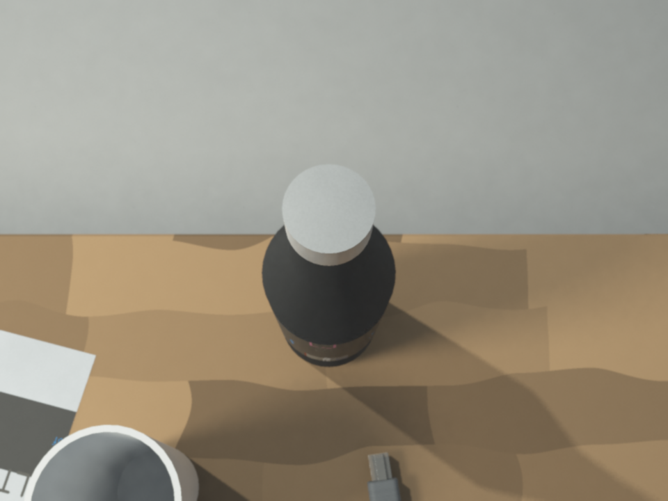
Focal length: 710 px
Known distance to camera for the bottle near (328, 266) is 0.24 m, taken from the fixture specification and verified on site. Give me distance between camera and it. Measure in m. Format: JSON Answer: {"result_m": 0.24}
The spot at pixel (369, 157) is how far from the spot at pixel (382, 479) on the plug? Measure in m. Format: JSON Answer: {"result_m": 0.822}
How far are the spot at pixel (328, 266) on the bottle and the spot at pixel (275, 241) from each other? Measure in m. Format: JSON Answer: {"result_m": 0.069}
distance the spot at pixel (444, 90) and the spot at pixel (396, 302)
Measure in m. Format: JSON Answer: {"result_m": 0.835}
